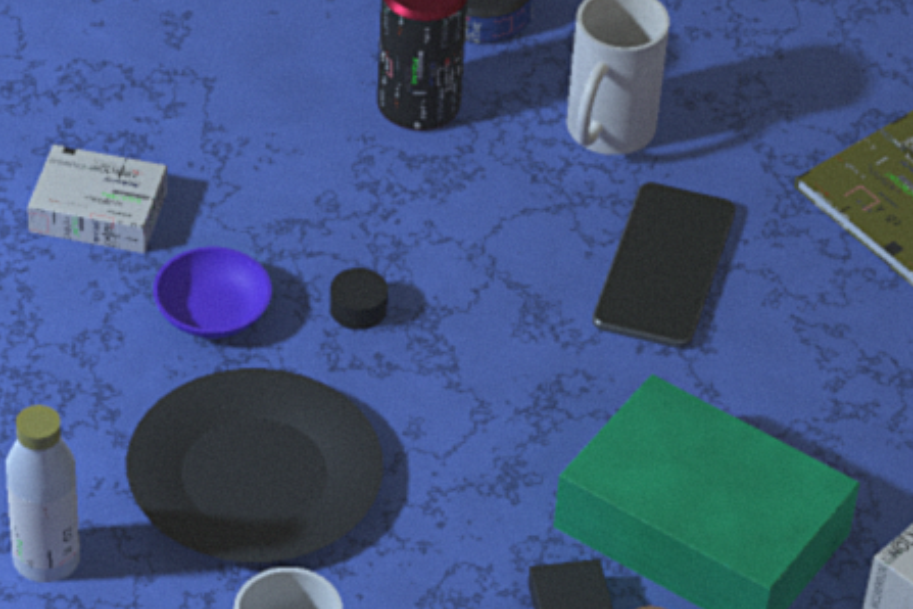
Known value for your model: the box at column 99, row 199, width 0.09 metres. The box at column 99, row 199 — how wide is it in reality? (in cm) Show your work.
True size ~ 9.0 cm (from the question)
There's nothing to calculate: the width is 9.0 cm.
